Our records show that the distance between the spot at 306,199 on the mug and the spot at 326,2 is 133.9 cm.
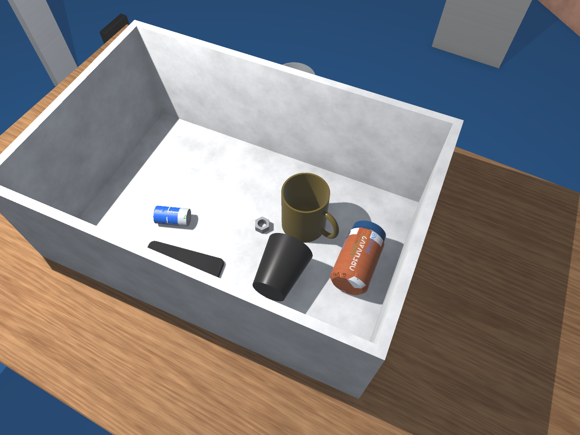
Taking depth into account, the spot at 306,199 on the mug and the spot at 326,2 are 133.9 cm apart.
